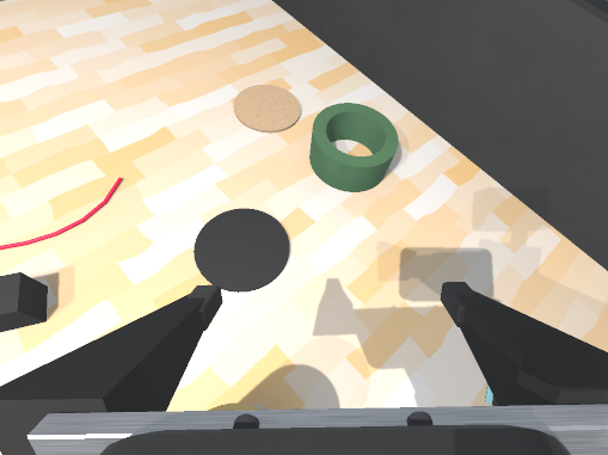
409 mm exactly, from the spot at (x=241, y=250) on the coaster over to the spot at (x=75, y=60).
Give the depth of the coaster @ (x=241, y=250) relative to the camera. 376 mm
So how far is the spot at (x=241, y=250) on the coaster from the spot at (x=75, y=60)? 409 mm
